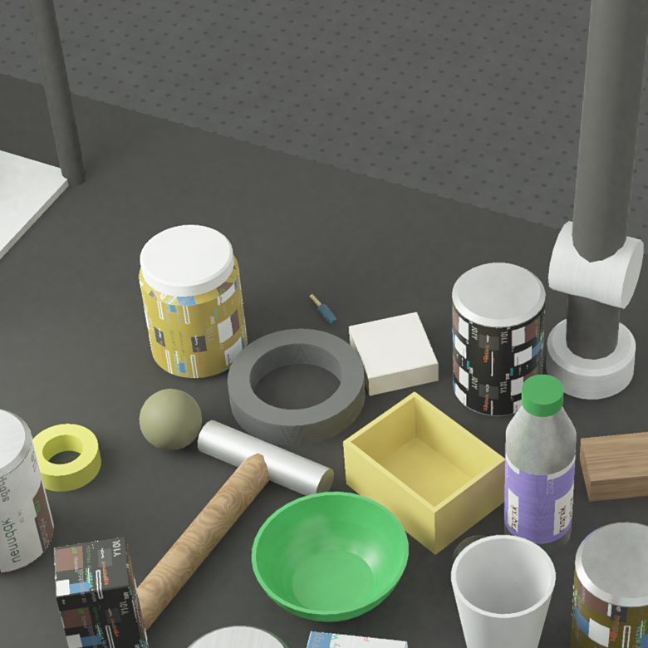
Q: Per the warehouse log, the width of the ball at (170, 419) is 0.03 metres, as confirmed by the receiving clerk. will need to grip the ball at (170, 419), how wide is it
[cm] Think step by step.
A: True size = 3.0 cm (your figure)
So the width is 3.0 cm.
